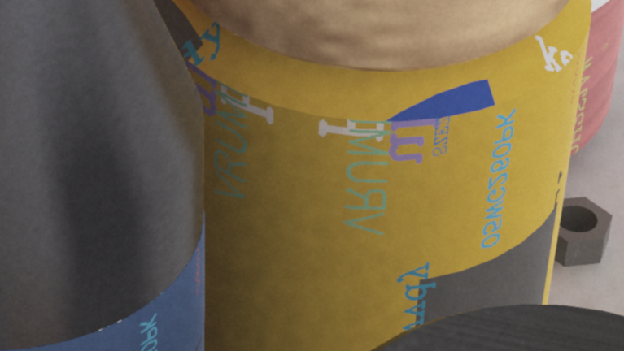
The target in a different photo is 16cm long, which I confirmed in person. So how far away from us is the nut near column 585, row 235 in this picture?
36.9cm
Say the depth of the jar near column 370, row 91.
25.6cm
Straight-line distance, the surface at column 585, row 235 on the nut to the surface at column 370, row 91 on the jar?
12.4cm
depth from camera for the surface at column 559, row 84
26.8cm
